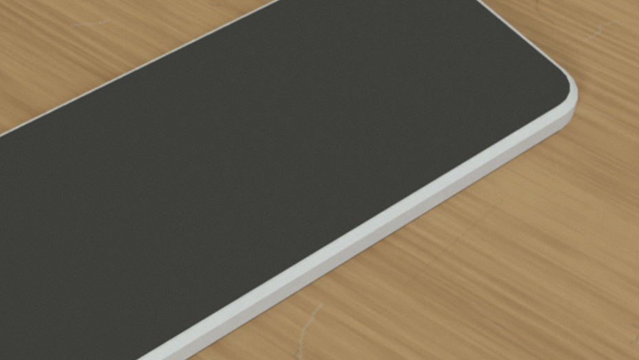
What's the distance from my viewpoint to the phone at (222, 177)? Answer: 0.257 metres
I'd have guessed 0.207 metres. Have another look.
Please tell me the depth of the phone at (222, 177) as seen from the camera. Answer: 0.257 metres
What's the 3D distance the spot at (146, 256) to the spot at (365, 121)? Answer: 0.06 metres
